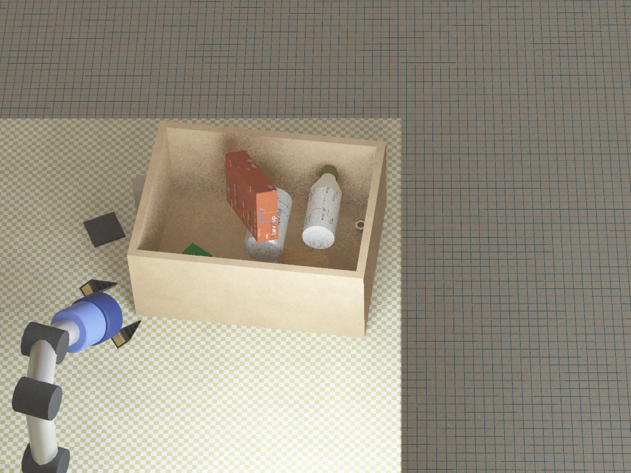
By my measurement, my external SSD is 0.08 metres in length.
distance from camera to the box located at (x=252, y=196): 3.75 metres
